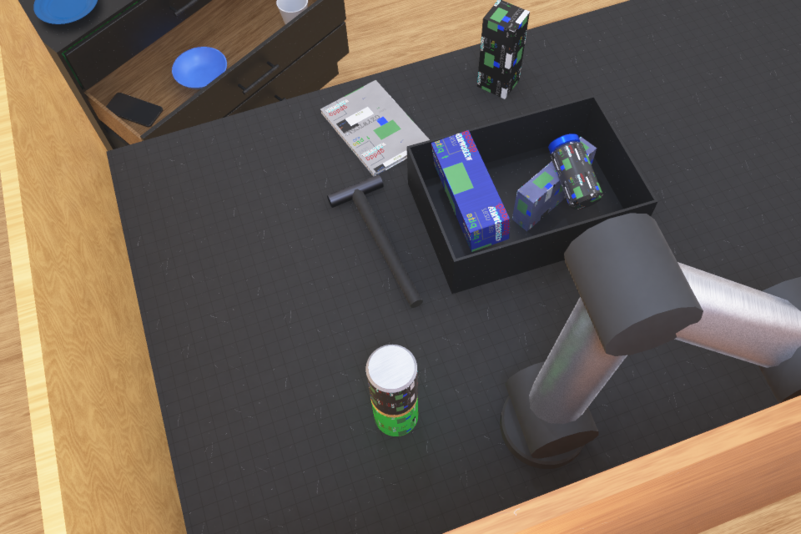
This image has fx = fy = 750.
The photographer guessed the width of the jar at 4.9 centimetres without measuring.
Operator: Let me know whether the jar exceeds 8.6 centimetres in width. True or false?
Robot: false
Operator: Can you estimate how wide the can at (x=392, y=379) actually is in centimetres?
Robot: Looks like 6.9 centimetres.
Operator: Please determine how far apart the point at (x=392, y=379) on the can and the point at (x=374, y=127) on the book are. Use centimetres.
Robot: I get 66.5 centimetres.
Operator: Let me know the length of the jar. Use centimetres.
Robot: Estimated 13.3 centimetres.
